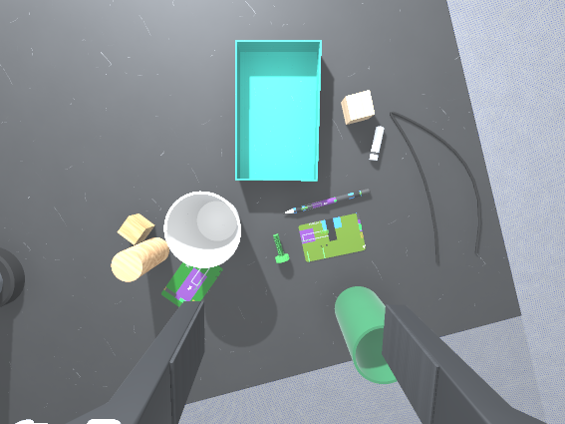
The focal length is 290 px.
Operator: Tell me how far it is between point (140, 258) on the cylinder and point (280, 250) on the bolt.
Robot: I'd say 17.8 cm.
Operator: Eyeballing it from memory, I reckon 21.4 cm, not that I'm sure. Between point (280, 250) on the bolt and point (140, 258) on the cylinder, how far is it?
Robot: I get 17.8 cm.
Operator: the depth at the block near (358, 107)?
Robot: The camera is 37 cm from the block near (358, 107).
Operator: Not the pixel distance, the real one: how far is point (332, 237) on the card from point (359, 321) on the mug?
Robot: It's about 12.1 cm.
